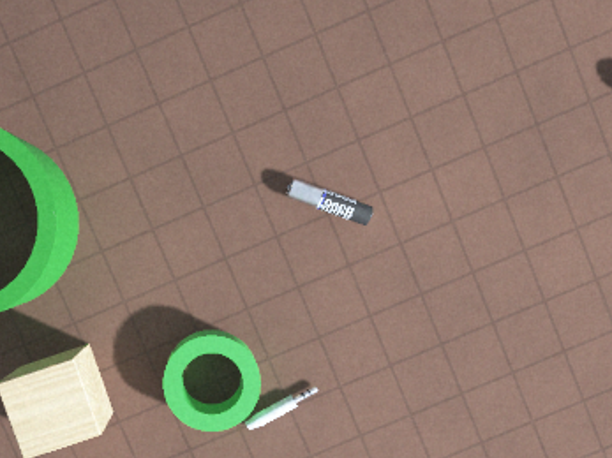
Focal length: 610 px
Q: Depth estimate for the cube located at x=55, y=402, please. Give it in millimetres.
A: 268 millimetres.
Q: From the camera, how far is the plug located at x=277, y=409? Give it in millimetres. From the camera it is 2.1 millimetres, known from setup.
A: That 2.1 millimetres doesn't fit this picture. I'd estimate 318 millimetres.
